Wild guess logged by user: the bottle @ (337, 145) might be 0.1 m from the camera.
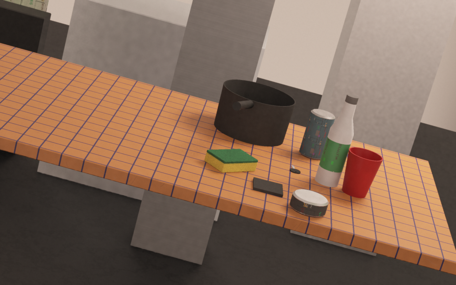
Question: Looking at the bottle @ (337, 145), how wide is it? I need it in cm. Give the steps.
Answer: Distance from the camera ≈ 266.6 cm
Edges: (327, 136), (350, 143)
Size in pixels = √((350 - 327)² + (143 - 136)²) = 24 px
Focal length ≈ 1090 px
True size = distance from the camera × size in pixels / focal length = 266.6 × 24 / 1090 = 5.9 cm
